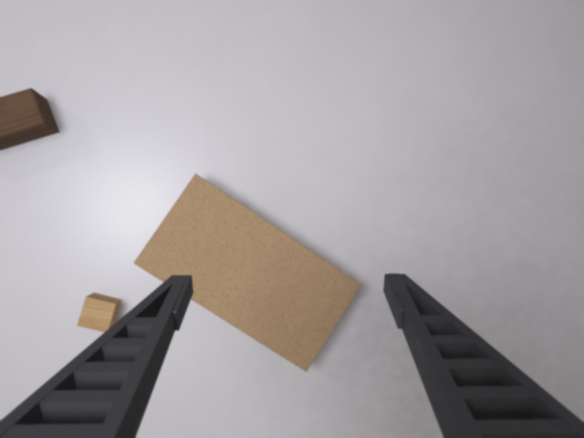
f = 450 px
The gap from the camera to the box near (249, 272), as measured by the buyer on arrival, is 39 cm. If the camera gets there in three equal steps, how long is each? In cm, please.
13 cm
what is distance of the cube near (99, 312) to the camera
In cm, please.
38.9 cm
